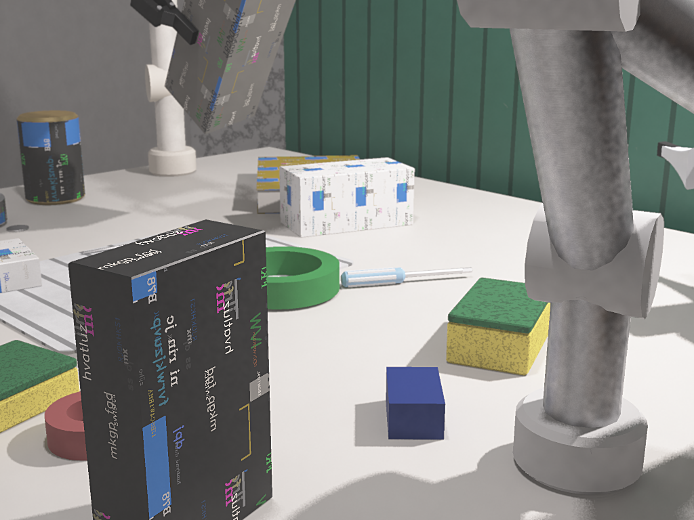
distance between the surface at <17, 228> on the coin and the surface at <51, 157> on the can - 12.9 cm.
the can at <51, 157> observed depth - 108.8 cm.
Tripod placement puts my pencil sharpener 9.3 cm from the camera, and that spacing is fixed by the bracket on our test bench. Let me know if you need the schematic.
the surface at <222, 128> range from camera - 460 cm.
